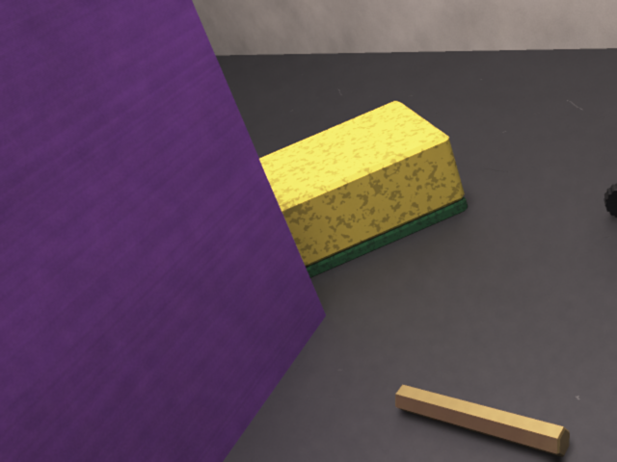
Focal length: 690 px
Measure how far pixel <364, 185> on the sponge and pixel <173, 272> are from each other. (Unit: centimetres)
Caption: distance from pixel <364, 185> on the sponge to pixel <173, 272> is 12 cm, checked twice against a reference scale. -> The stated value is 12 cm.
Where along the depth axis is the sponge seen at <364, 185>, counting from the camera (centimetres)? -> It's 31.9 cm away.
